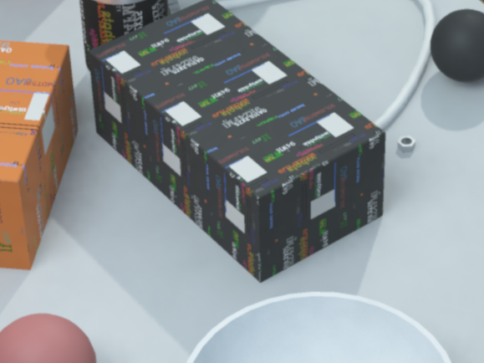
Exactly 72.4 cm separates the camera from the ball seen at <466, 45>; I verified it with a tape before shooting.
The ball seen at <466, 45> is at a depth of 72.4 cm.
